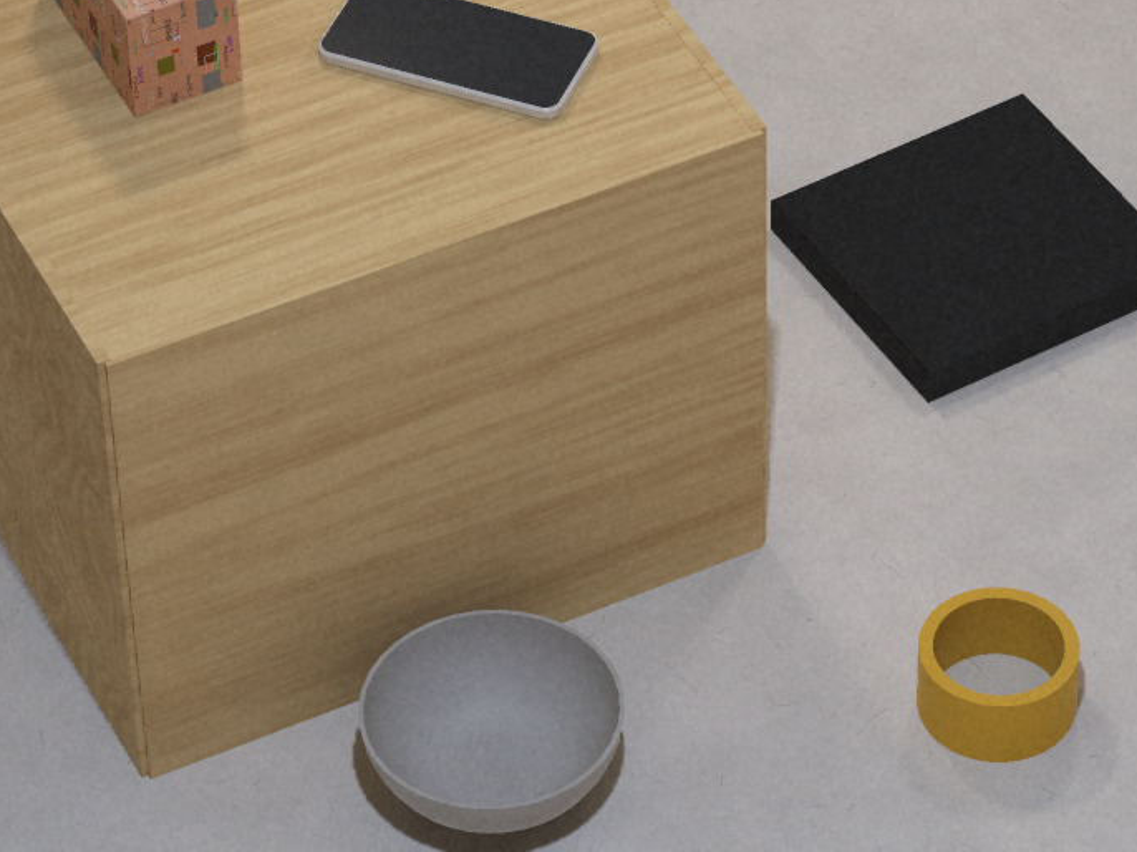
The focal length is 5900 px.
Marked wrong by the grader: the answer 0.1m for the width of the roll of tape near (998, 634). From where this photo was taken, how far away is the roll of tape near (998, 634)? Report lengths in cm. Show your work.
Actual span: about 9.1 cm
Opposite edges: (919, 670), (1078, 678)
Apparent span = sqrt((1078 - 919)^2 + (678 - 670)^2) = 159 px
Distance = focal length * actual span / apparent span = 5900 * 9.1 / 159 = 337.7 cm
